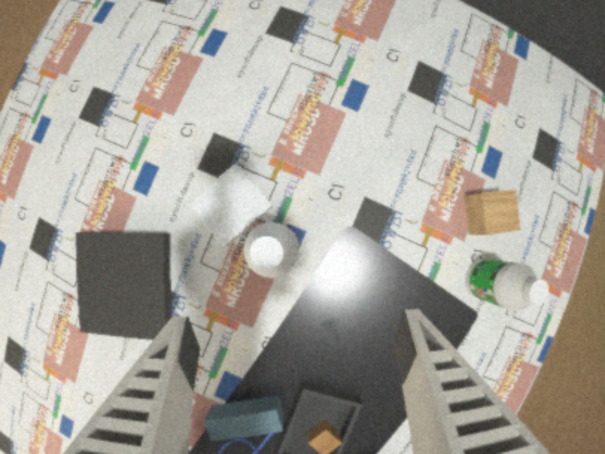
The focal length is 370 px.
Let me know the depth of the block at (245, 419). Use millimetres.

About 472 millimeters

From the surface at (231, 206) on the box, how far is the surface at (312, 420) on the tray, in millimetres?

About 344 millimeters

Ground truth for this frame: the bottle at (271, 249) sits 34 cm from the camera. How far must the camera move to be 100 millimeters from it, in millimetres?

240 millimeters

